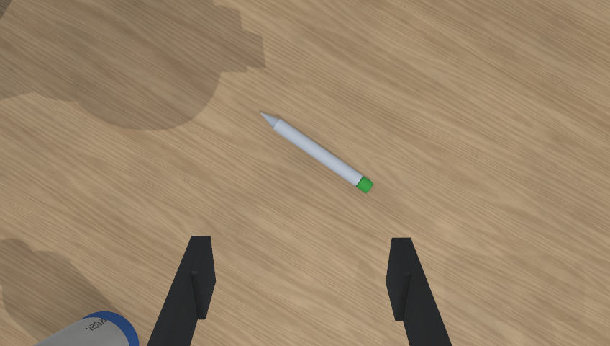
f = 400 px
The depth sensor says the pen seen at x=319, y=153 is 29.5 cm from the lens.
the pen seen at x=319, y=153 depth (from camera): 29.5 cm.
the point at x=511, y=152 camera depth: 30.3 cm.
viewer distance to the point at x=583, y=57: 30.6 cm.
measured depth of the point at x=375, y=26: 30.9 cm.
